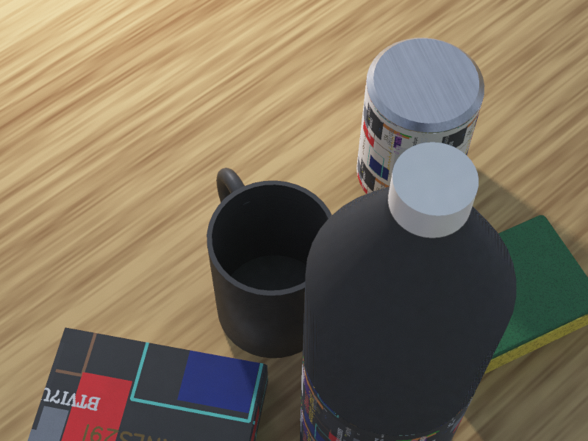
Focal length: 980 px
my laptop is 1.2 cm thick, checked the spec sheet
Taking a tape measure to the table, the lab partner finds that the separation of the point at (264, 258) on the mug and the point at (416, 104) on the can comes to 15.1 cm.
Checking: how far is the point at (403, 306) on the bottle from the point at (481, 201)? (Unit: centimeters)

34.2 centimetres

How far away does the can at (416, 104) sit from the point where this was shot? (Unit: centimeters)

60.2 centimetres

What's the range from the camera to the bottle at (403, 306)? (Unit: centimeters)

37 centimetres

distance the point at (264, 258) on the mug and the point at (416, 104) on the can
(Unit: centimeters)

15.1 centimetres

